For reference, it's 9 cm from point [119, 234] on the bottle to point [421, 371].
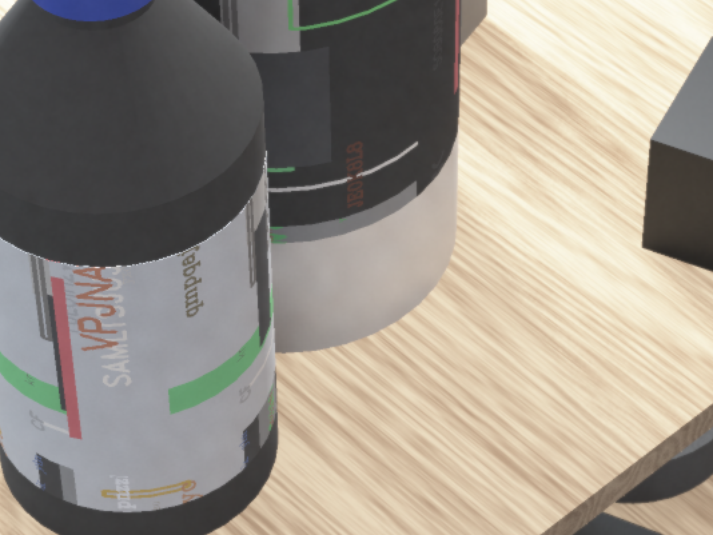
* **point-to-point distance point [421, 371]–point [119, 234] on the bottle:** 9 cm.
